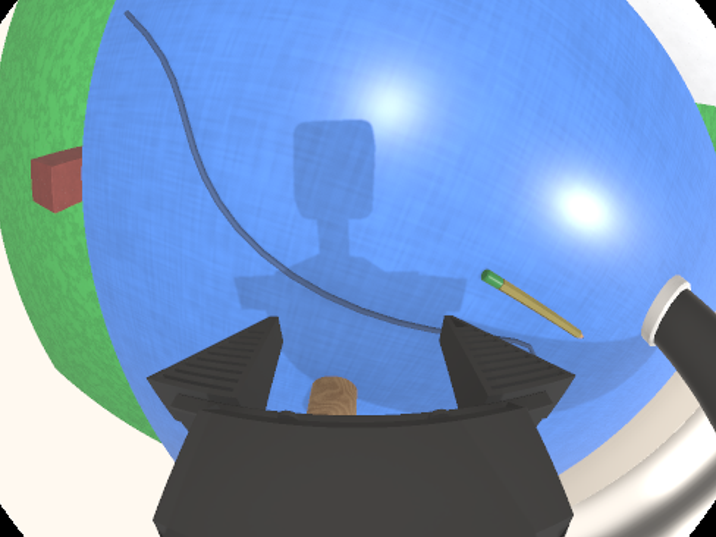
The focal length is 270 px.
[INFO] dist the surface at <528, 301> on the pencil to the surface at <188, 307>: 23.8 cm.
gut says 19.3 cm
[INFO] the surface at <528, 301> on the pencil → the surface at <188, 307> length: 23.8 cm.
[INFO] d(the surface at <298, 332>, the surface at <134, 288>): 14.6 cm.
